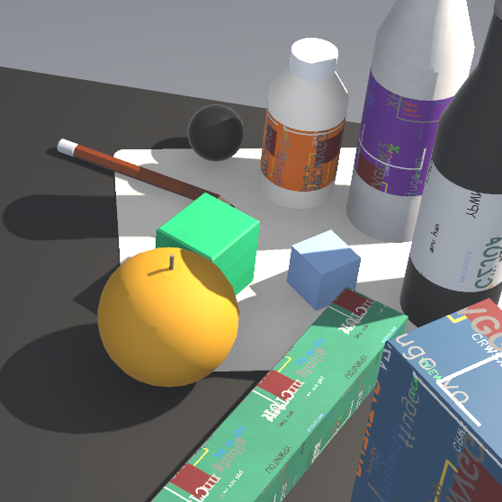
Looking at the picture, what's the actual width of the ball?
Approximately 39 millimetres
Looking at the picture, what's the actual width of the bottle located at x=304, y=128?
Approximately 51 millimetres
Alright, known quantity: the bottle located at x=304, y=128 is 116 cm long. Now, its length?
Roughly 116 millimetres. The 116 cm figure must have the wrong number or unit.
